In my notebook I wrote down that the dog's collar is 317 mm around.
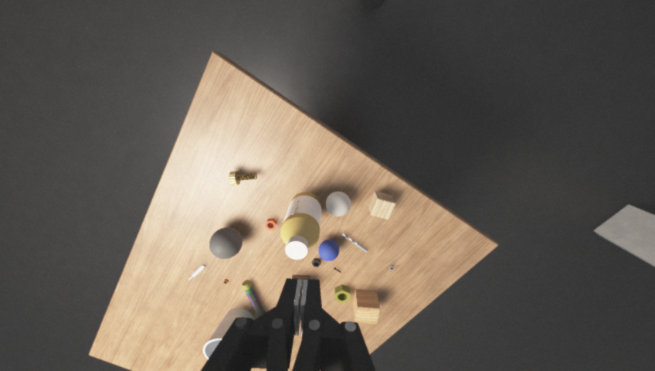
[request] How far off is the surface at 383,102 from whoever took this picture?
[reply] 967 mm
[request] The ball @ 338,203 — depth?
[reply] 385 mm
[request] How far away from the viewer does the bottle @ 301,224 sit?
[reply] 336 mm
